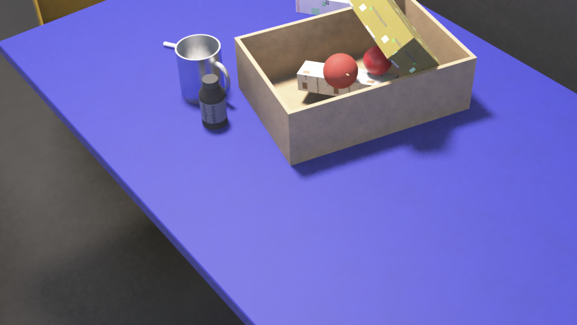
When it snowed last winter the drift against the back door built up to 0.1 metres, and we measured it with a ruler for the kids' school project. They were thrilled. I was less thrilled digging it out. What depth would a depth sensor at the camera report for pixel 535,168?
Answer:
Approx. 1.5 metres.
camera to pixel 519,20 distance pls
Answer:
Approx. 1.8 metres.
